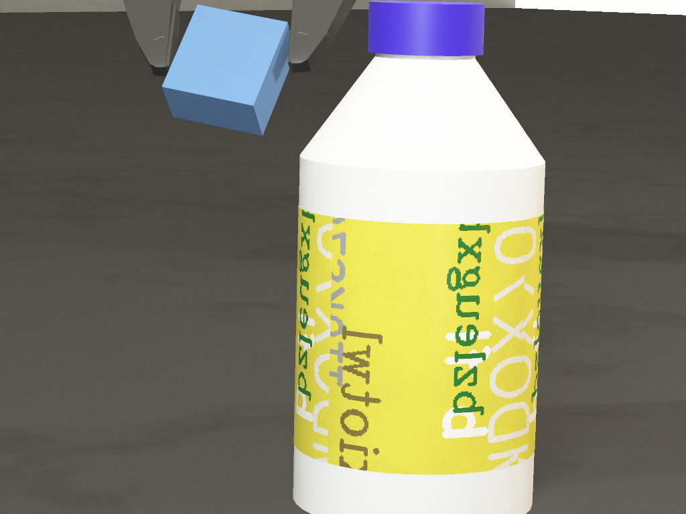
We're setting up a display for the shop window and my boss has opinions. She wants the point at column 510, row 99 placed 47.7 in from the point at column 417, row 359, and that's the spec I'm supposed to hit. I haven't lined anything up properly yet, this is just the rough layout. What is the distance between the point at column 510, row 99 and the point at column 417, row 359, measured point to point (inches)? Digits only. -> 62.9
